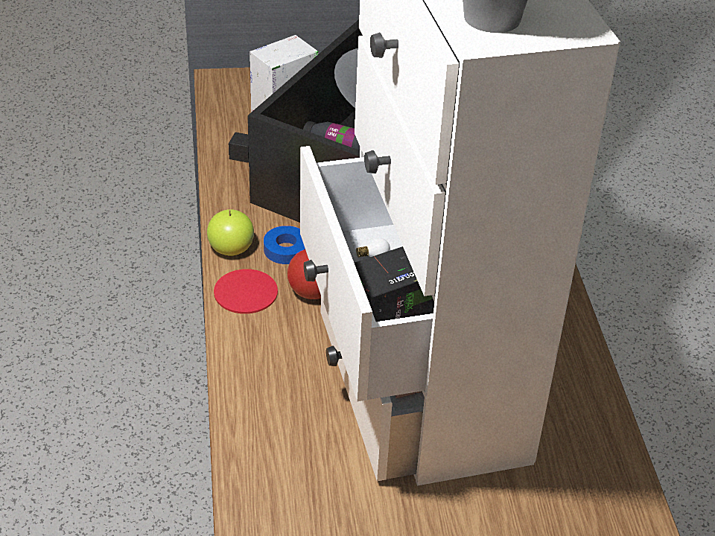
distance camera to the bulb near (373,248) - 1.65 m
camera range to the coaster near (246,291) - 1.85 m
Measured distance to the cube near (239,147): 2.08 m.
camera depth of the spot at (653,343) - 3.12 m
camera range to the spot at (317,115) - 2.09 m
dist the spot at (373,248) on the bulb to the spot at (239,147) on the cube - 0.51 m
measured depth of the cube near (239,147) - 2.08 m
